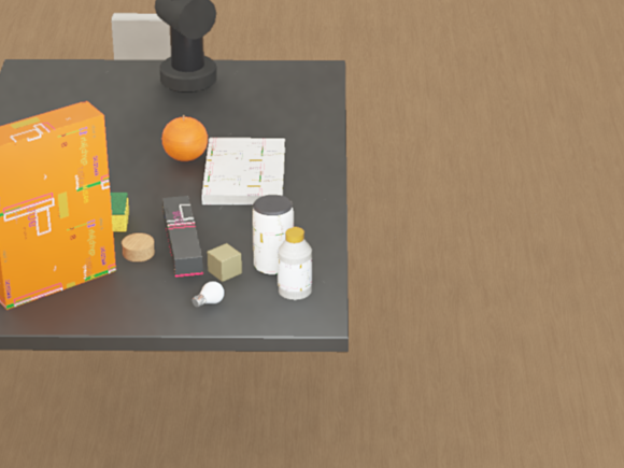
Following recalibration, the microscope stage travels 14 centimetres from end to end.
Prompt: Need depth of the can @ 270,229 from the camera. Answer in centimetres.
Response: 272

